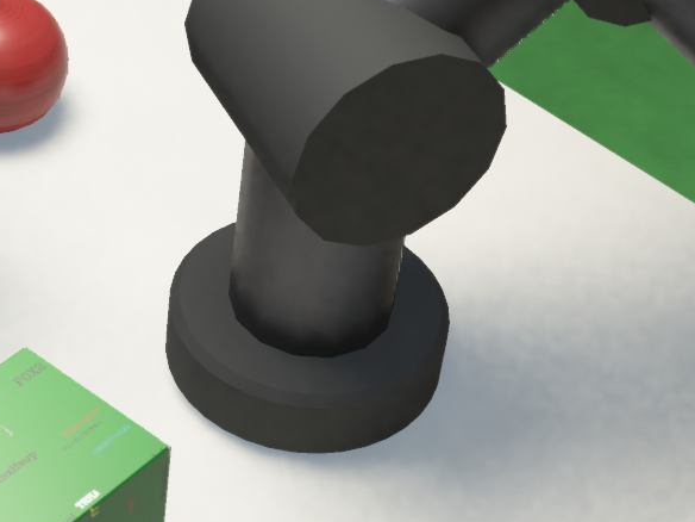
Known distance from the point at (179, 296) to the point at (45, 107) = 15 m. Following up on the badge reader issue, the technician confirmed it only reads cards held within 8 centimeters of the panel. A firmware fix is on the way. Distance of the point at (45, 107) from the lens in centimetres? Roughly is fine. 106 centimeters.
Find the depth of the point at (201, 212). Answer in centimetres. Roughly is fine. 105 centimeters.
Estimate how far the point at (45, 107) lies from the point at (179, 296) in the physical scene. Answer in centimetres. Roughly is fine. About 15 centimeters, going by the photo. Is 15 m a typo?
